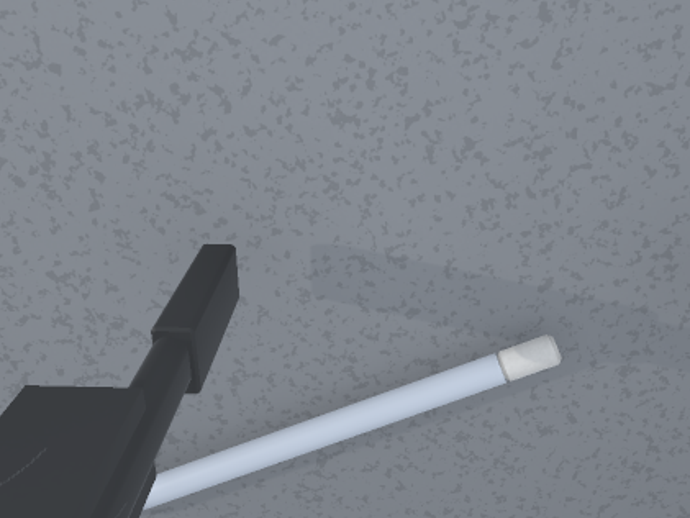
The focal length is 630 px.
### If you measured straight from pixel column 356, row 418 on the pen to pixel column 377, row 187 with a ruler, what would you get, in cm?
The distance is about 5.9 cm.

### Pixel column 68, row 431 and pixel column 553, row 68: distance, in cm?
My estimate is 10.7 cm.

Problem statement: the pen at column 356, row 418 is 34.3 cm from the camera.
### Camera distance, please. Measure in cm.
34.3 cm, as you mentioned.

